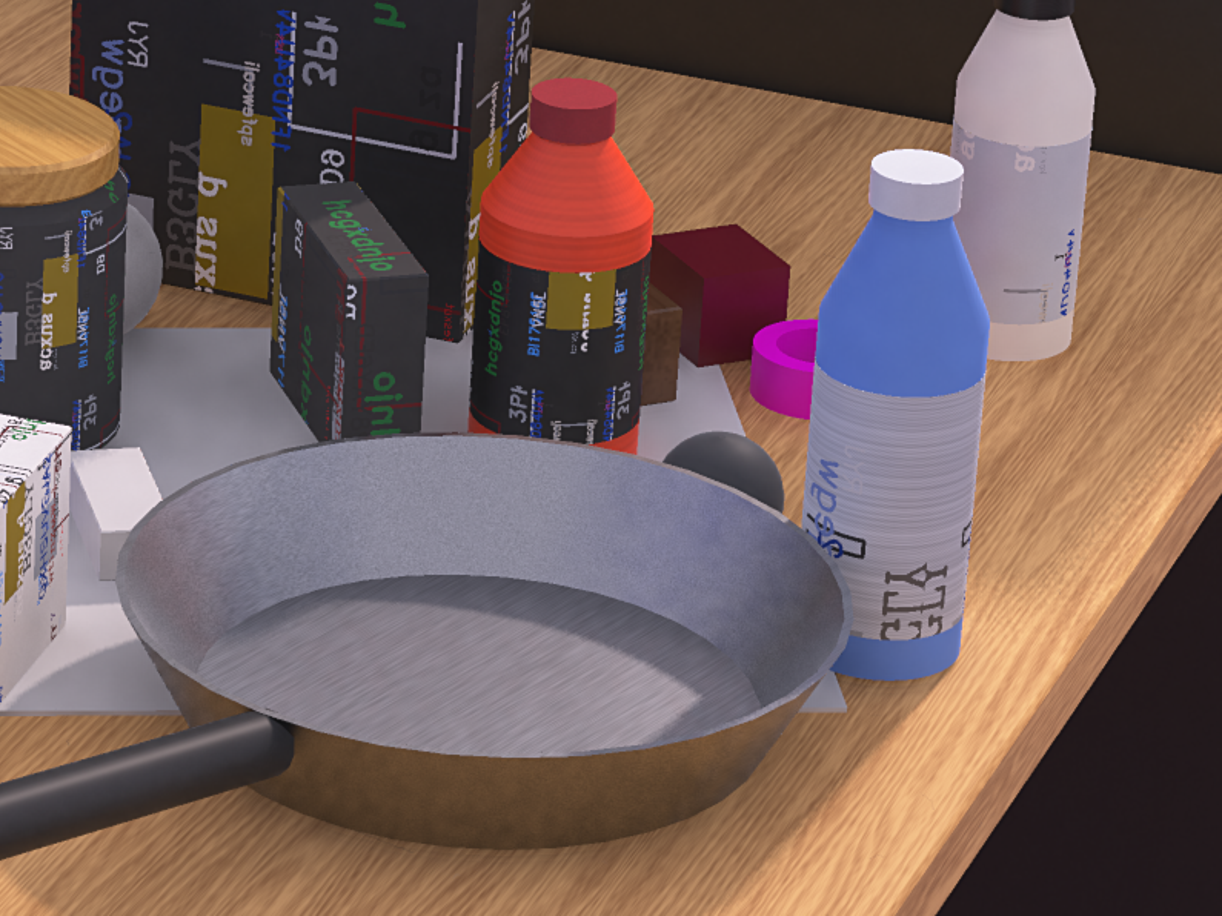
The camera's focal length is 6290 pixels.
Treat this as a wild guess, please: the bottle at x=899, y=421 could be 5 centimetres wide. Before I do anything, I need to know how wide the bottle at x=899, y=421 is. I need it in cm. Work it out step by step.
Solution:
Depth ≈ 206.9 cm
Opposite edges: (812, 407), (979, 422)
Size in the image = sqrt((979 - 812)^2 + (422 - 407)^2) = 168 px
Actual size = depth * size in the image / focal length = 206.9 * 168 / 6290 = 5.5 cm
